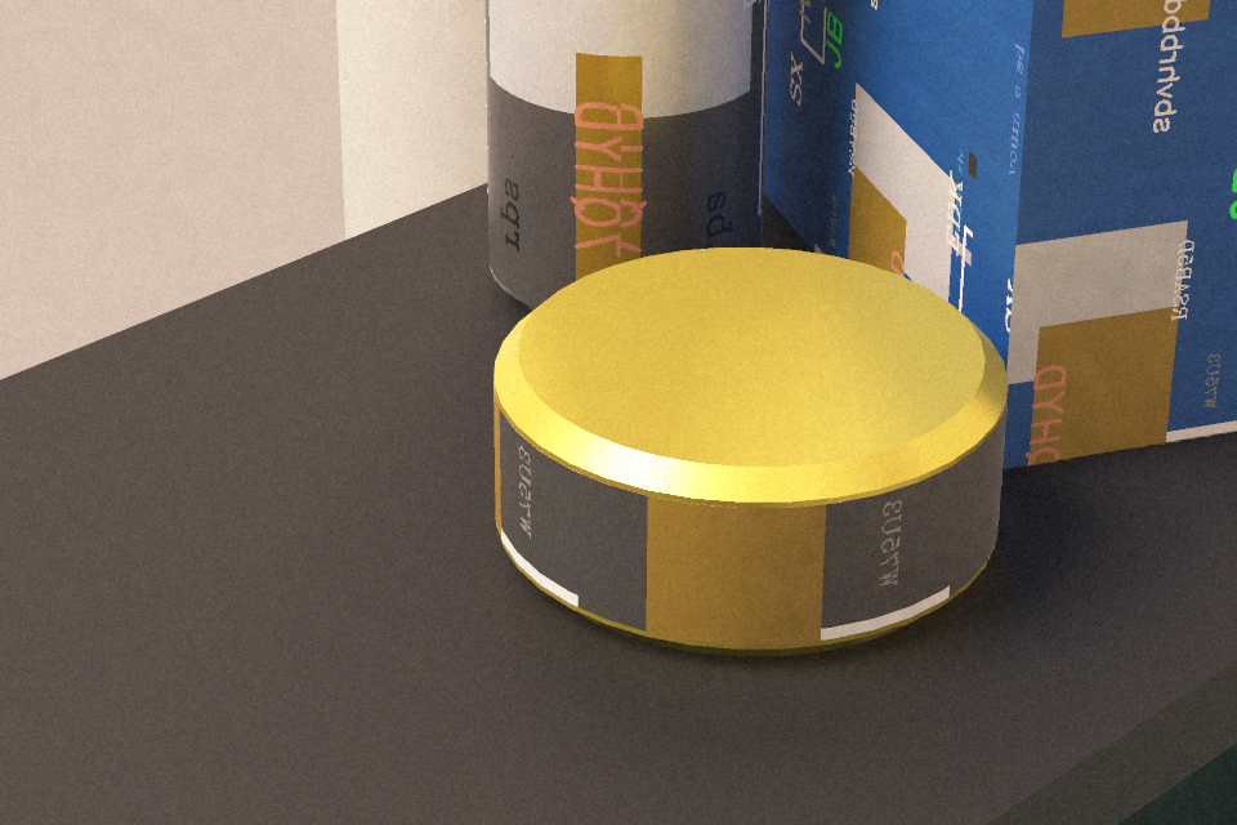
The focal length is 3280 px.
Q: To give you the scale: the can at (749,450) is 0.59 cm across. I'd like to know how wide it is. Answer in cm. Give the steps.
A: 0.59 cm can't be right, so I'll go by the picture.
Depth: about 53.3 cm
Edges: (495, 451), (1003, 451)
Size in the image = 1003 - 495 = 508 px
Physical size = depth * size in the image / focal length = 53.3 * 508 / 3280 = 8.3 cm
